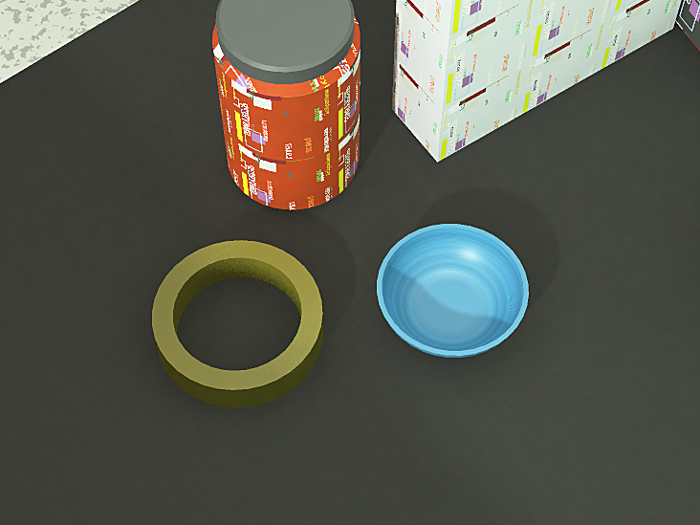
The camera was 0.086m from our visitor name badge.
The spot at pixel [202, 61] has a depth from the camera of 0.971m.
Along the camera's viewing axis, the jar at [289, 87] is 0.801m out.
